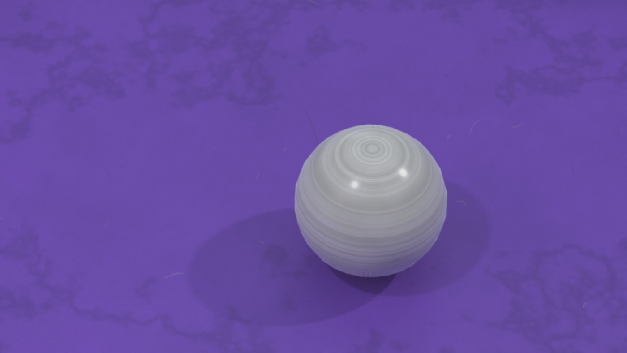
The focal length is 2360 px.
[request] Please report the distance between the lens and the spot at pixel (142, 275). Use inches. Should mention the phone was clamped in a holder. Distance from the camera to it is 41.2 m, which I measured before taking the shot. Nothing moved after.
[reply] Roughly 41.2 in. The 41.2 m figure must have the wrong number or unit.
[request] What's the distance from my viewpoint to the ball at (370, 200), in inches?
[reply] approx. 39.3 in
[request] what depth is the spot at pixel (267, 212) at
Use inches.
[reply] approx. 42.2 in
